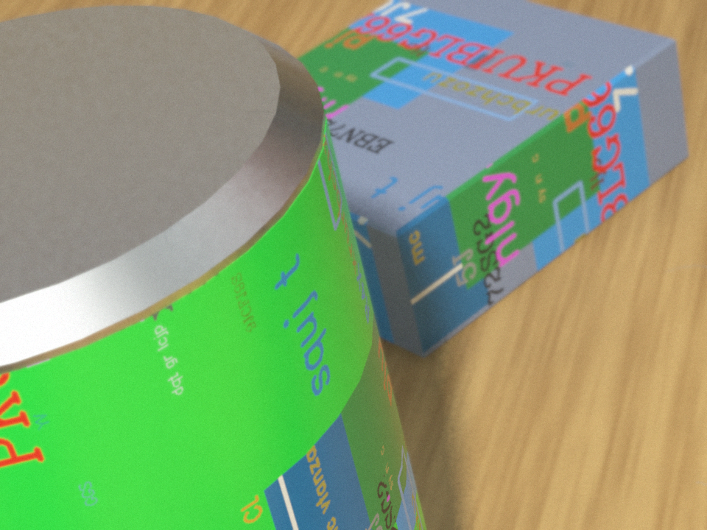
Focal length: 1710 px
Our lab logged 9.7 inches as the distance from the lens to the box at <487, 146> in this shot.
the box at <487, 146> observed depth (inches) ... 9.7
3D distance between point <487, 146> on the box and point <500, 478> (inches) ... 2
